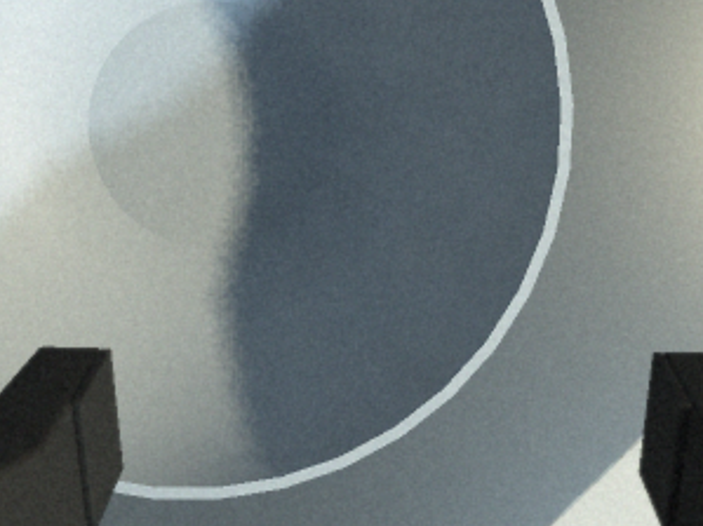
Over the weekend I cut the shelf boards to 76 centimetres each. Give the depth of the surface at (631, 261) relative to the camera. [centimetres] 32
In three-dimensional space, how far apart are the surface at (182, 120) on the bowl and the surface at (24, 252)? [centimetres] 6
